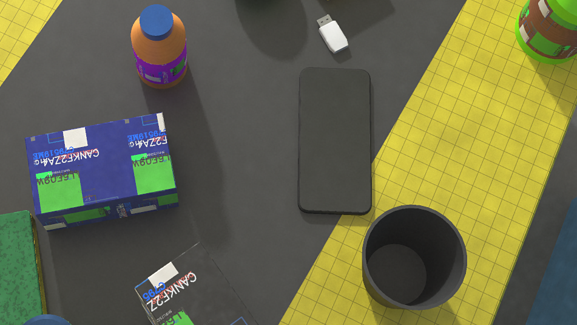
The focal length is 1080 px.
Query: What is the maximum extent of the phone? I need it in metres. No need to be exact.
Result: That's around 0.14 m.
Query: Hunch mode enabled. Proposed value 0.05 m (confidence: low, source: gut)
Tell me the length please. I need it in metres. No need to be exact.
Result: It comes to about 0.14 m.
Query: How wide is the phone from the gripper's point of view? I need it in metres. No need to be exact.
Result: I'd estimate 0.07 m.
